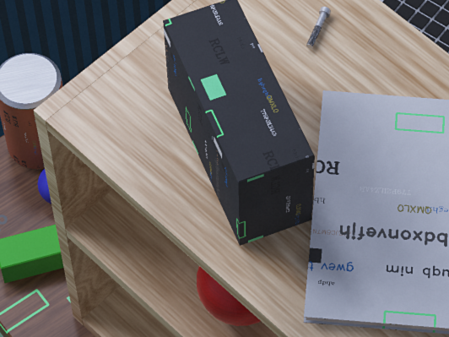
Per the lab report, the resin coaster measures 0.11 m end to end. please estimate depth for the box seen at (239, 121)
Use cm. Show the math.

Physical size ≈ 18.3 cm
Edge pixels: (190, 11), (289, 227)
Size in pixels = sqrt((289 - 190)^2 + (227 - 11)^2) = 238 px
Focal length ≈ 1840 px
Distance = focal length * physical size / size in pixels = 1840 * 18.3 / 238 = 141.5 cm
